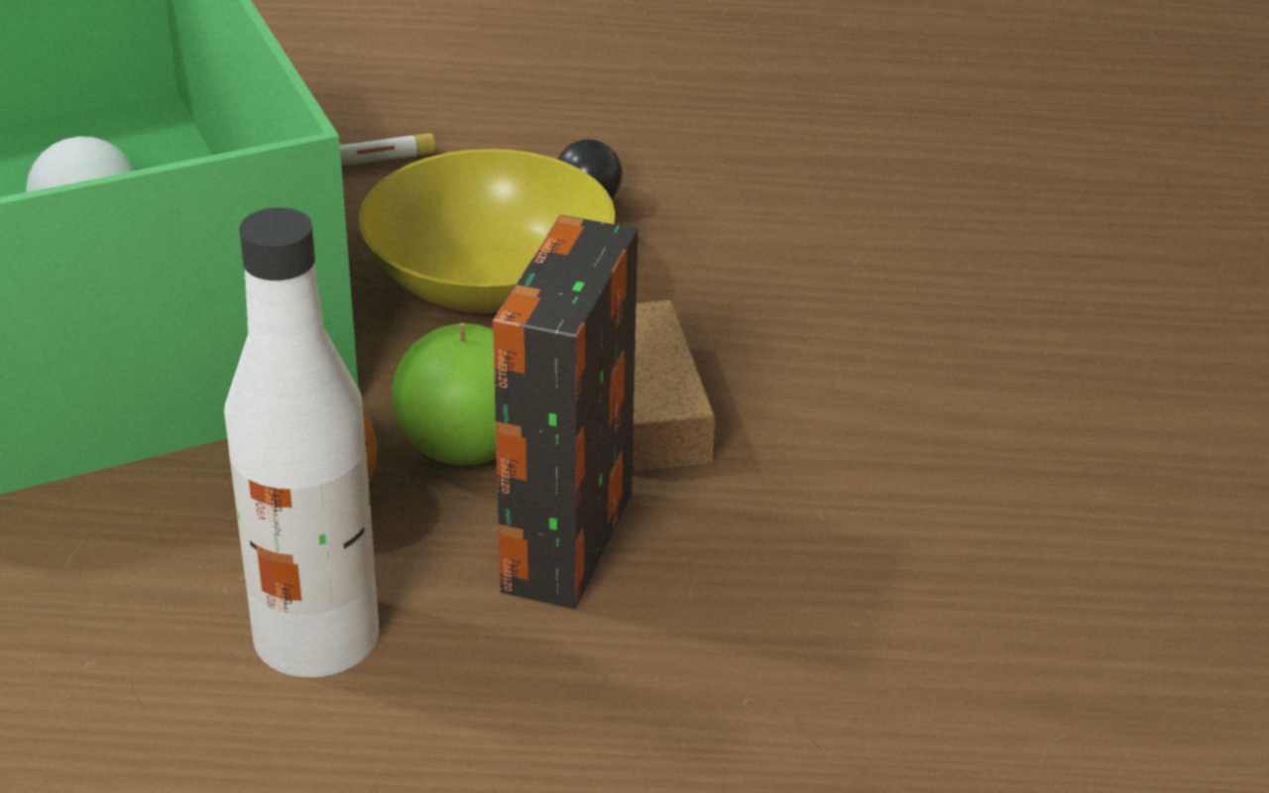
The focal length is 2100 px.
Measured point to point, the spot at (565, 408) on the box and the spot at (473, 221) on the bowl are 35.7 centimeters apart.
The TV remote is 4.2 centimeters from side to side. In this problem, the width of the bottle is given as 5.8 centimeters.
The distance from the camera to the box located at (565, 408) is 94.7 centimeters.
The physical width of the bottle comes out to 5.8 centimeters.
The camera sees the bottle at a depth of 90.4 centimeters.
